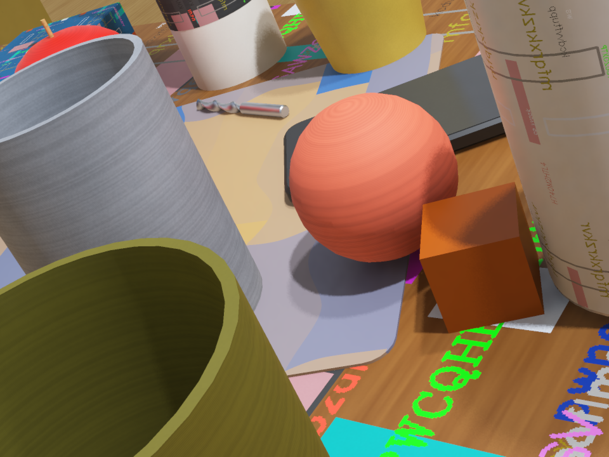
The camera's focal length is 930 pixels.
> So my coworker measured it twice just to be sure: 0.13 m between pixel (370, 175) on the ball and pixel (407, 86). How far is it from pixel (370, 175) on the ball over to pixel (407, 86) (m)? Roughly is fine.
0.13 m
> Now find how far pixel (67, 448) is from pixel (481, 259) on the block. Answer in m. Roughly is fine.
0.11 m
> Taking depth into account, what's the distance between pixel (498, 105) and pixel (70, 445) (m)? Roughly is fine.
0.13 m
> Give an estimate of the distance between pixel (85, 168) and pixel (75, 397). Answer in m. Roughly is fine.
0.08 m
